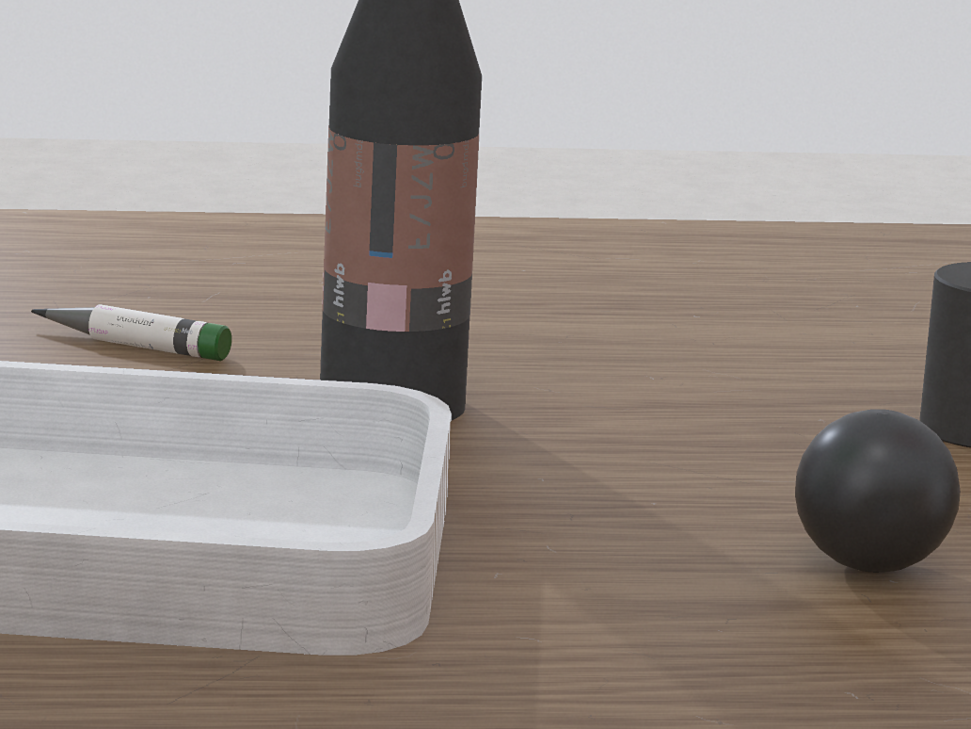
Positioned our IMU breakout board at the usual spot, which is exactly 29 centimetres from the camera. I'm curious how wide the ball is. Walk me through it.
Distance from the camera: about 94.6 cm
Opposite edges: (796, 504), (957, 477)
Apparent span = sqrt((957 - 796)^2 + (504 - 477)^2) = 163 px
Focal length: about 2750 px
Physical span = distance from the camera * apparent span / focal length = 94.6 * 163 / 2750 = 5.6 cm
